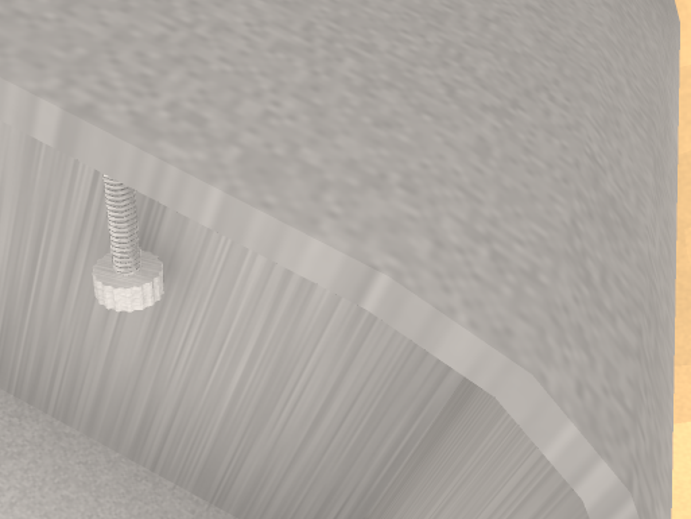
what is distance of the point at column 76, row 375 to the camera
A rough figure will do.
7 in
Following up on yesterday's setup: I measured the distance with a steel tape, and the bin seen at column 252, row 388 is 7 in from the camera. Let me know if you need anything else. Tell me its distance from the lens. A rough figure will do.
7 in
